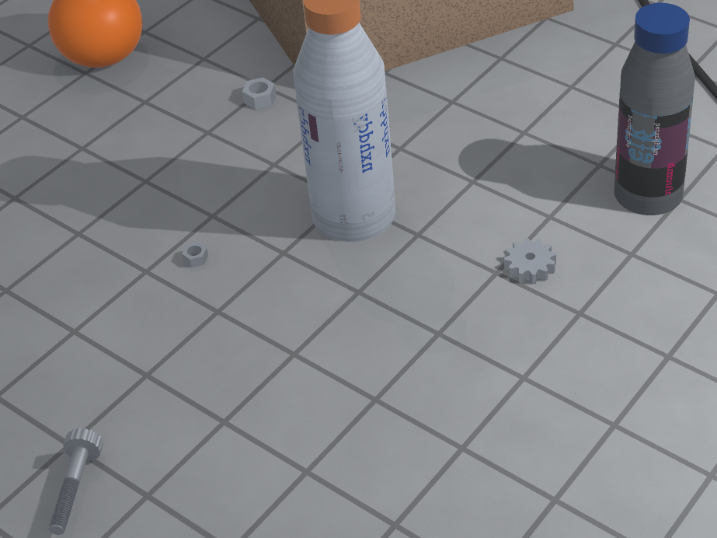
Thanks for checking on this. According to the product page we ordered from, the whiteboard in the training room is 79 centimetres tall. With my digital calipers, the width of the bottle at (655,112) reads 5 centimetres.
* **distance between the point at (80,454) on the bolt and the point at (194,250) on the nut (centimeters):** 20
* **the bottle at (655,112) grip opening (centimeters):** 5
